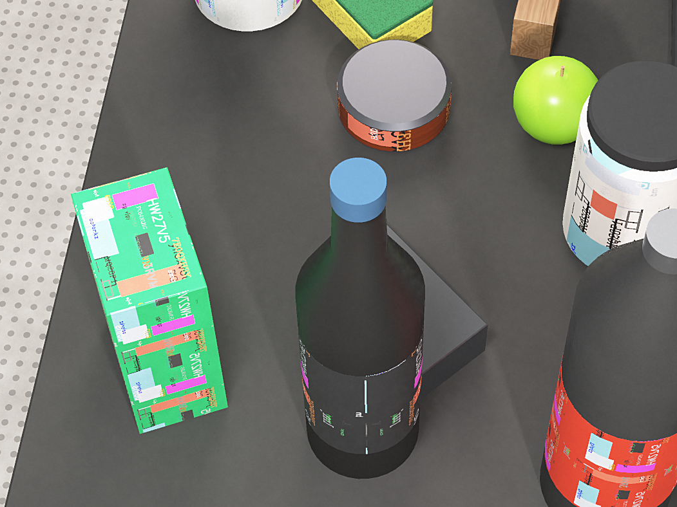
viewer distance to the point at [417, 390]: 106.6cm.
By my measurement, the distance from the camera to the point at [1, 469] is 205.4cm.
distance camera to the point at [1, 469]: 205.4cm.
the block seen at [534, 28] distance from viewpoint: 127.6cm.
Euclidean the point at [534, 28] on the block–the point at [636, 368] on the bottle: 44.1cm.
